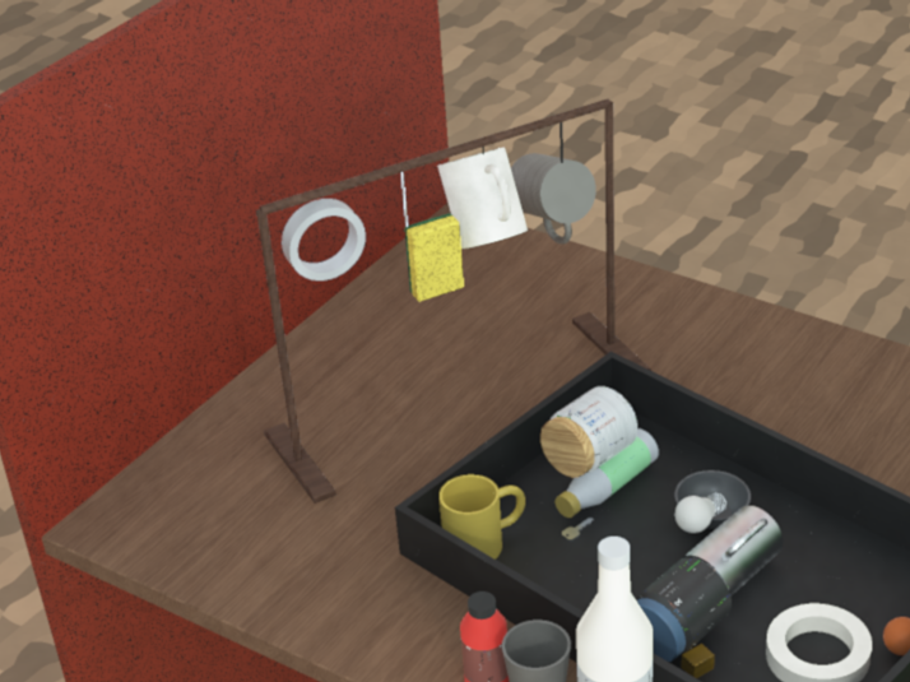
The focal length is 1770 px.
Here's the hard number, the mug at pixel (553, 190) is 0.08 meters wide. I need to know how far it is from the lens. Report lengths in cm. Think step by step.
Physical size ~ 8.0 cm (given)
Edge pixels: (520, 158), (583, 216)
Size in pixels = sqrt((583 - 520)**2 + (216 - 158)**2) = 86 px
Distance = focal length * physical size / size in pixels = 1770 * 8.0 / 86 = 164.7 cm
